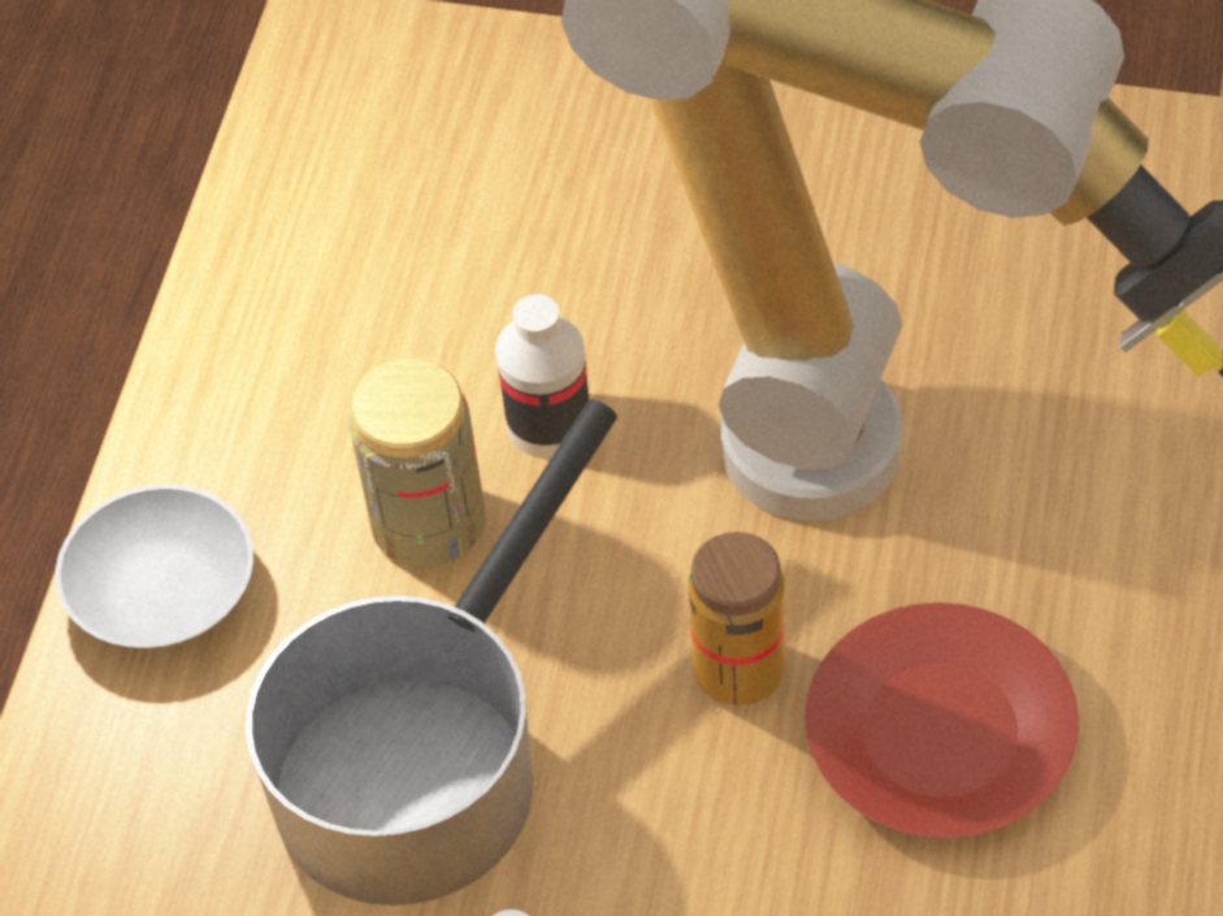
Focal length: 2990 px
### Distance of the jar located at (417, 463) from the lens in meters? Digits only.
1.9

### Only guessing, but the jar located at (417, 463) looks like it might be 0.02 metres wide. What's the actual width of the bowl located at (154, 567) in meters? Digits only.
0.13

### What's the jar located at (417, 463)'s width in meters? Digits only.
0.08

